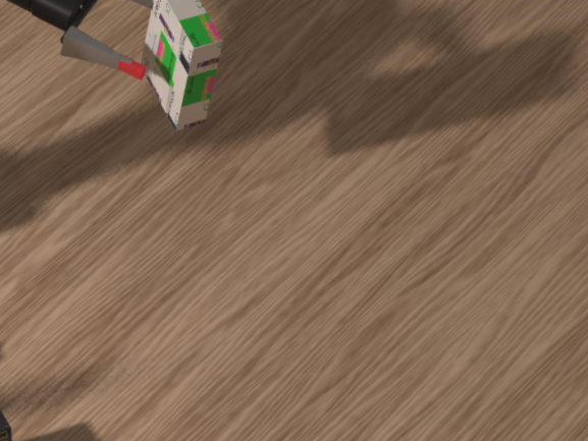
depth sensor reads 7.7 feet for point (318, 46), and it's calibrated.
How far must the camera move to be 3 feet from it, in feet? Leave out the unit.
4.7
